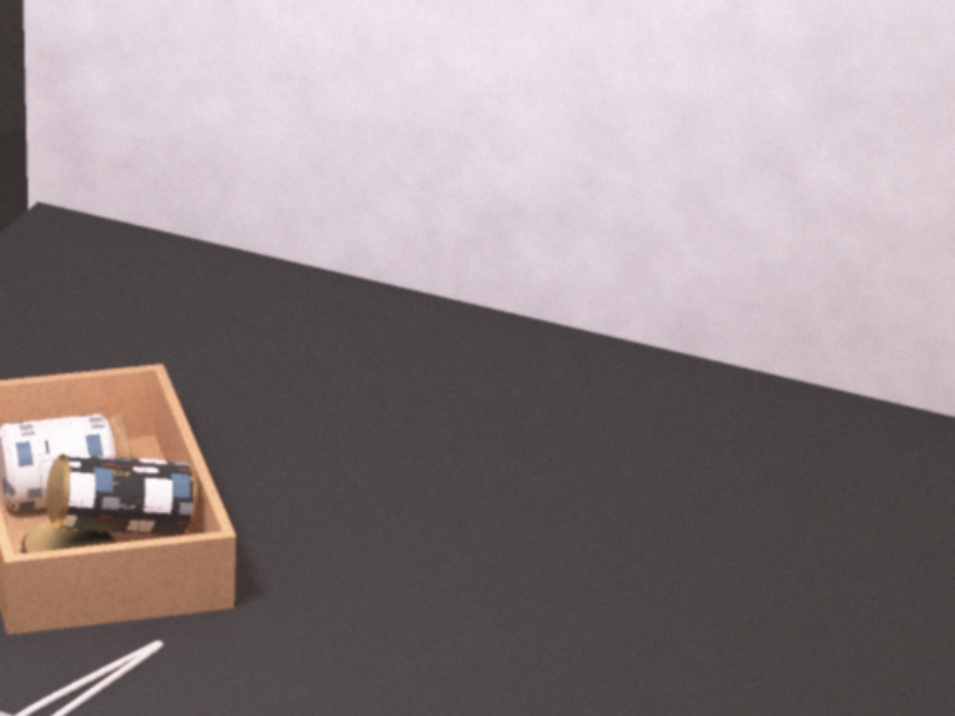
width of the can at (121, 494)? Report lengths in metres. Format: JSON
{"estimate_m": 0.06}
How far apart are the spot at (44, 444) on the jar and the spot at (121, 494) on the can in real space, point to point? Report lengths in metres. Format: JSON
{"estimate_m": 0.12}
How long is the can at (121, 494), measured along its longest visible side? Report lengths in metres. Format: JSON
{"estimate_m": 0.13}
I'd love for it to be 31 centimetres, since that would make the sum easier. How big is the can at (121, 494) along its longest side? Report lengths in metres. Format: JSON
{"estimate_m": 0.13}
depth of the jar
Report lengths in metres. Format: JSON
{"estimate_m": 2.55}
